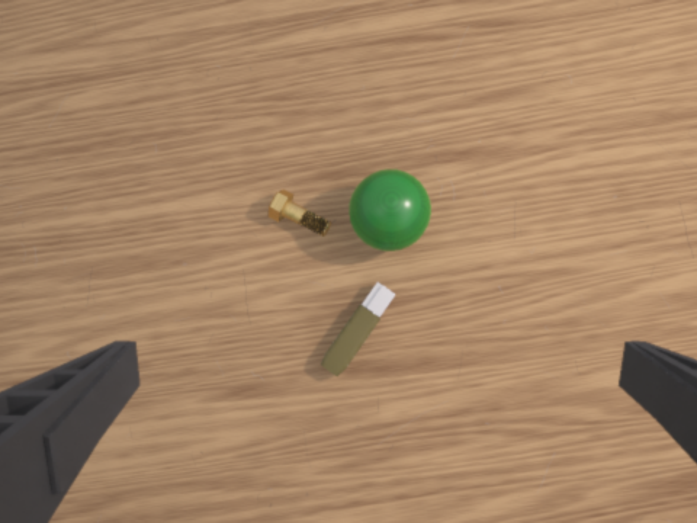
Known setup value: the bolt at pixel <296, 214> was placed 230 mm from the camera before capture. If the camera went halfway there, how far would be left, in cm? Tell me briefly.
That comes to 11.5 cm.
